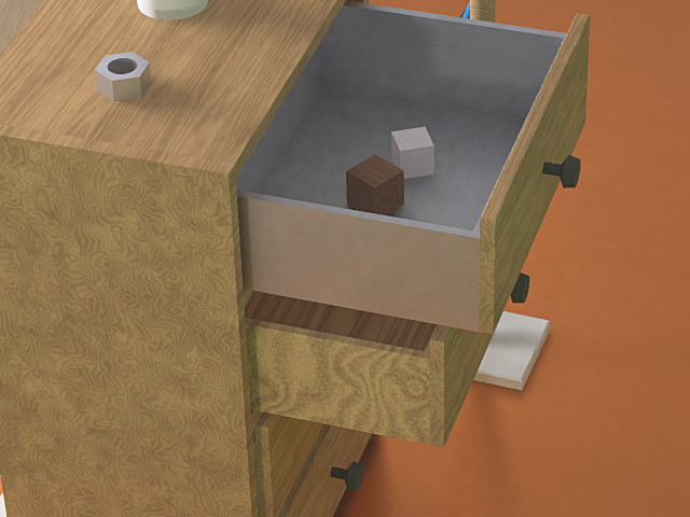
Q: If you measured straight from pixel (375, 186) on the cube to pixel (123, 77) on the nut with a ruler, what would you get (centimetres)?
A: ~23 centimeters
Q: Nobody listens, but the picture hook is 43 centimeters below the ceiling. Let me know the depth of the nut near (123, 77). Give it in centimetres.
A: ~189 centimeters
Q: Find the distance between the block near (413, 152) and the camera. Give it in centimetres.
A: ~201 centimeters
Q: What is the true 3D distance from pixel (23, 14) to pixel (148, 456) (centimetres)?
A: ~279 centimeters
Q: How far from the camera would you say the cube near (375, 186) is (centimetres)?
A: ~195 centimeters
